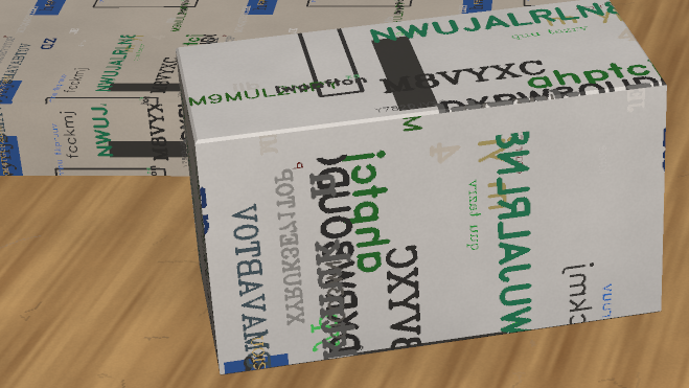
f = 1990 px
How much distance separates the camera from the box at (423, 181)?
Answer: approx. 547 mm
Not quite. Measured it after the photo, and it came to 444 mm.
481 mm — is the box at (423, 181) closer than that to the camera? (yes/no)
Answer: yes
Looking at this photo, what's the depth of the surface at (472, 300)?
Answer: approx. 462 mm
